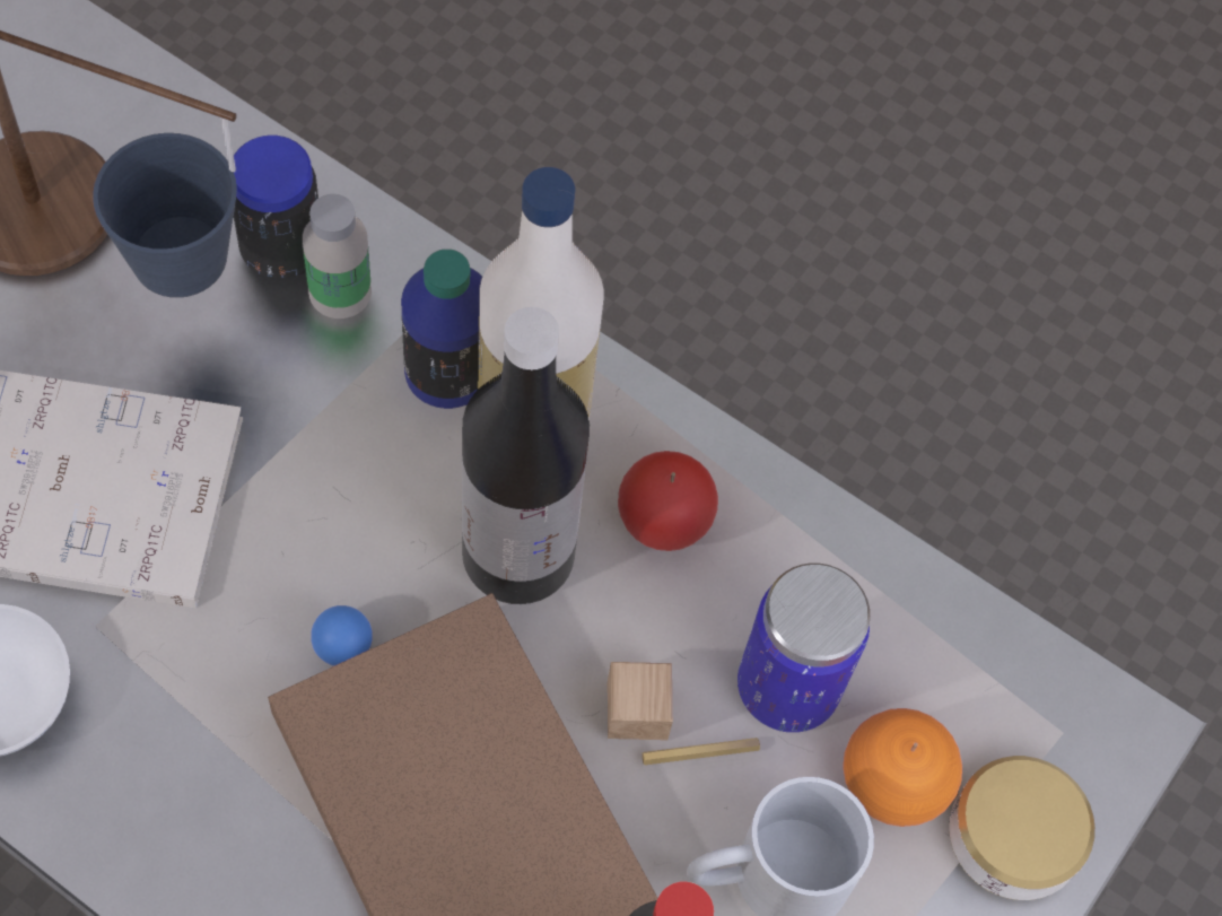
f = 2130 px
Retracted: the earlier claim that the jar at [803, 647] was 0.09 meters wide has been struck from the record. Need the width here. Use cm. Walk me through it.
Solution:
Distance ≈ 128.4 cm
Edges: (751, 630), (855, 665)
Size in pixels = √((855 - 751)² + (665 - 630)²) = 110 px
Physical size = distance · size in pixels / focal length = 128.4 · 110 / 2130 = 6.6 cm
